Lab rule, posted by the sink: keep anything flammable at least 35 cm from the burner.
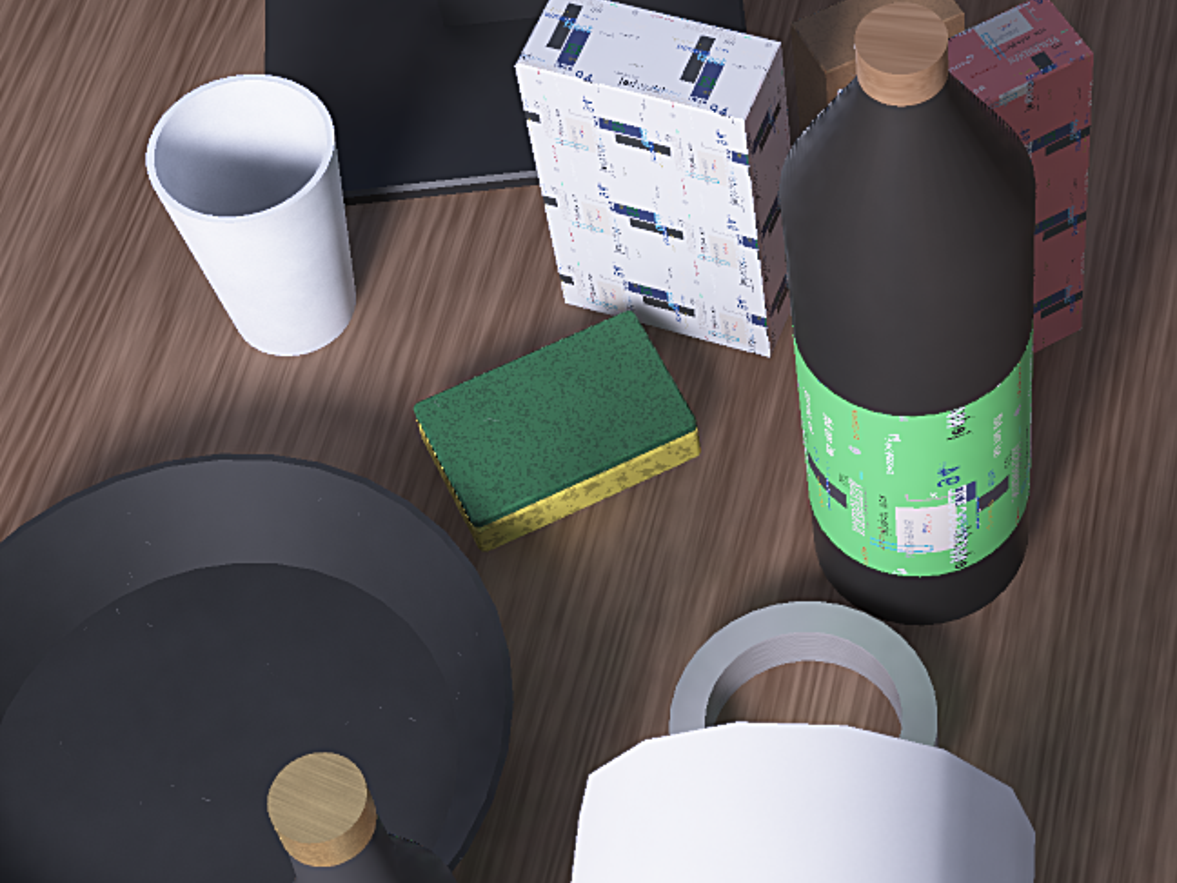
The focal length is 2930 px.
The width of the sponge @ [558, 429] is 6.9 cm.
